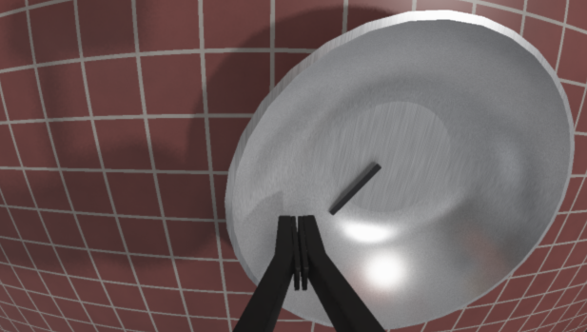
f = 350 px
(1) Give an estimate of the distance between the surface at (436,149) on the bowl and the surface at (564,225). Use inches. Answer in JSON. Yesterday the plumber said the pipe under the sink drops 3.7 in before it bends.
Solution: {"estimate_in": 6.6}
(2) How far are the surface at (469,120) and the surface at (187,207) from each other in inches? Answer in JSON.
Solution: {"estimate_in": 6.8}
